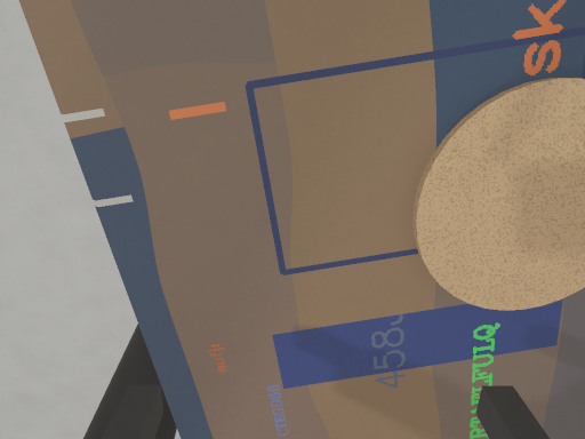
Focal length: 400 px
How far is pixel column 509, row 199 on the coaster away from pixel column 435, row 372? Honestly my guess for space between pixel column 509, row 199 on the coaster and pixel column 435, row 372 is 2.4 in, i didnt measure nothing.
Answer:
3.5 in
